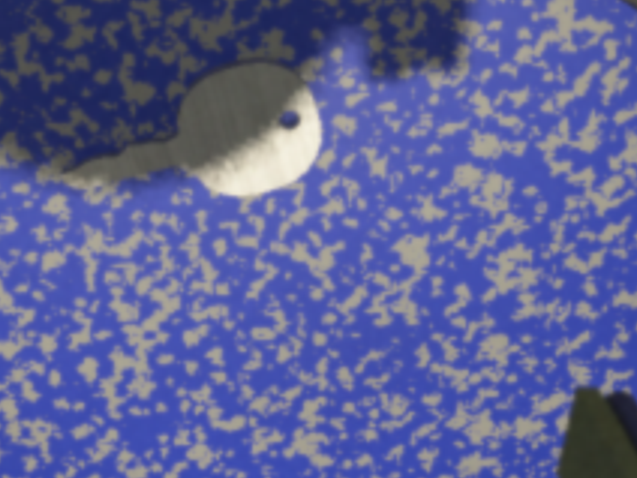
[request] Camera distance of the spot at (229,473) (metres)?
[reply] ~0.24 m
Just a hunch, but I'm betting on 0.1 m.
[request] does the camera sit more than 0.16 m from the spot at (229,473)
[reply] Yes
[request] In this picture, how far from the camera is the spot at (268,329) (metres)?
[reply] ~0.22 m
